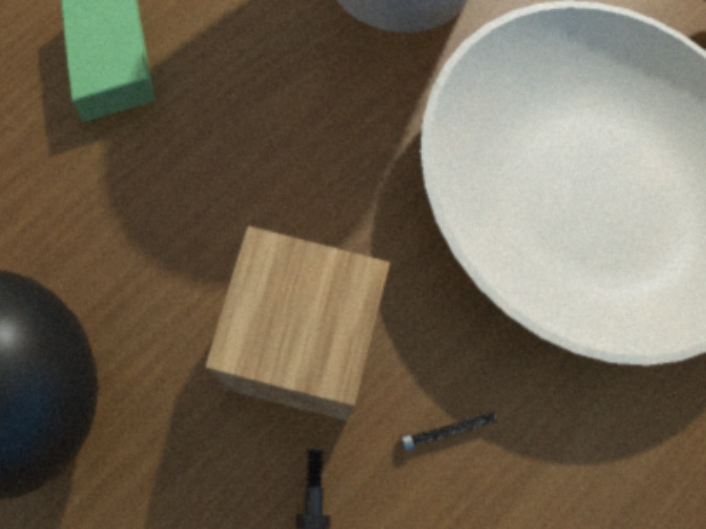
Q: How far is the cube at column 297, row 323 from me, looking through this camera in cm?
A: 19.7
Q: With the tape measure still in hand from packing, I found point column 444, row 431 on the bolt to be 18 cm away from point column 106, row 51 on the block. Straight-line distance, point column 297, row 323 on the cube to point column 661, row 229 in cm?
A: 14.5
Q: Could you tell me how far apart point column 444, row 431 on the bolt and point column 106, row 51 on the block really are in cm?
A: 18
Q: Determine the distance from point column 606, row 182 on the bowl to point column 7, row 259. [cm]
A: 22.1
